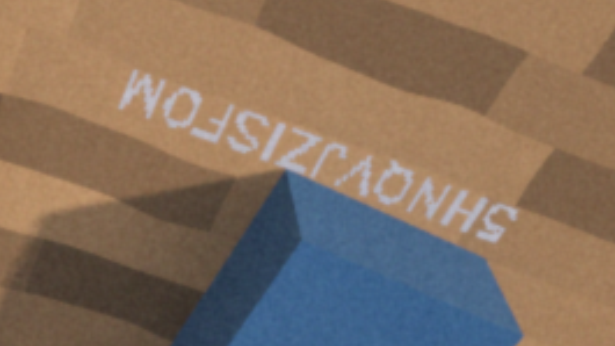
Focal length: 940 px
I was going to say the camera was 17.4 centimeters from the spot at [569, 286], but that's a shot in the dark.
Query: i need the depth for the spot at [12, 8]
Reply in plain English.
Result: Along the camera's viewing axis, the spot at [12, 8] is 13.2 centimeters out.
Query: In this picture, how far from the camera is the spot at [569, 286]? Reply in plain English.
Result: The range from the camera to the spot at [569, 286] is 17 centimeters.
